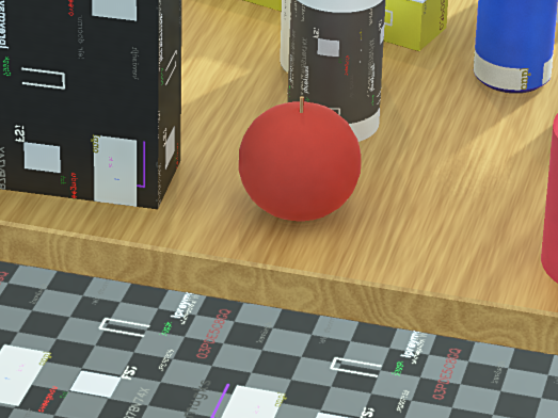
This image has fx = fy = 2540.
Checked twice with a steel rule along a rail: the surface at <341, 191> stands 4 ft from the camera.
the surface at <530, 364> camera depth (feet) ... 7
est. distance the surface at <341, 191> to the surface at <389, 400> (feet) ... 3
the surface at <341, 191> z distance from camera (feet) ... 4
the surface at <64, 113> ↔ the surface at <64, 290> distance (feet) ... 3
